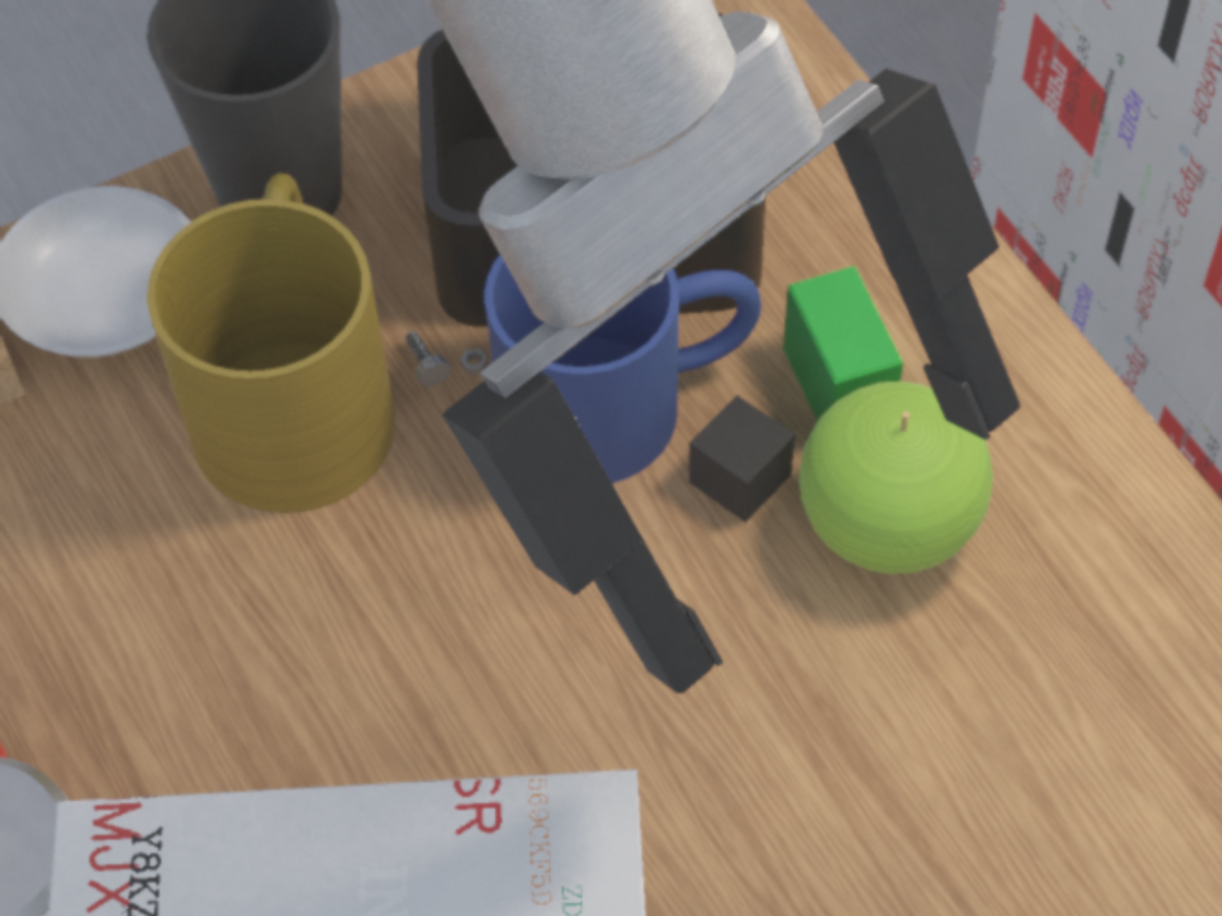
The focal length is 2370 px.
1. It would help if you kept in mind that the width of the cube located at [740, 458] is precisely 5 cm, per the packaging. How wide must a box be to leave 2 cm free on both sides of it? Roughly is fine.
That would be 9 cm.
